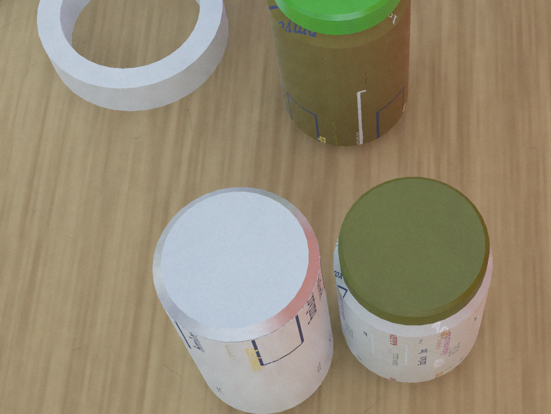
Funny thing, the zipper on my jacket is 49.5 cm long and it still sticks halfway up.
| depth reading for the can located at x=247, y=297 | 41.6 cm |
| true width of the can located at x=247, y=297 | 6.3 cm |
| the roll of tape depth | 57 cm |
